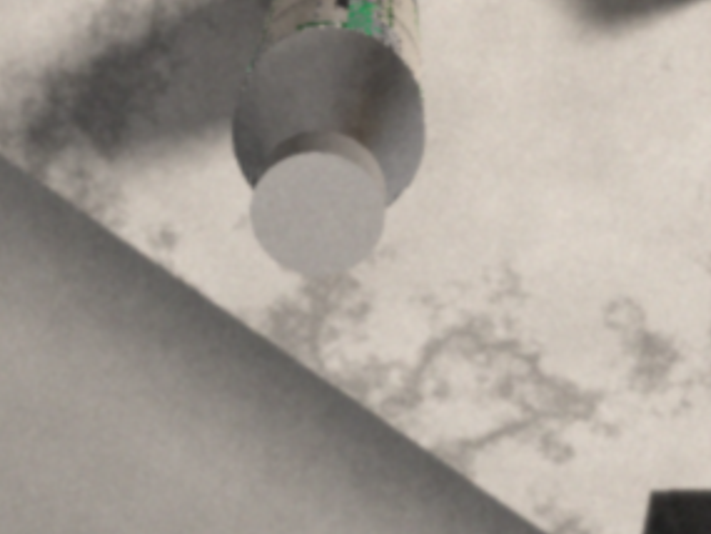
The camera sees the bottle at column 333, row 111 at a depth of 278 mm.
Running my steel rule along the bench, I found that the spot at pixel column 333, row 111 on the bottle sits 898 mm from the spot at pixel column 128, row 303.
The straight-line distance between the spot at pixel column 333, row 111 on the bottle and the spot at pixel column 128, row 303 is 898 mm.
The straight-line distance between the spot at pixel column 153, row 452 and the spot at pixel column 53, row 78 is 862 mm.
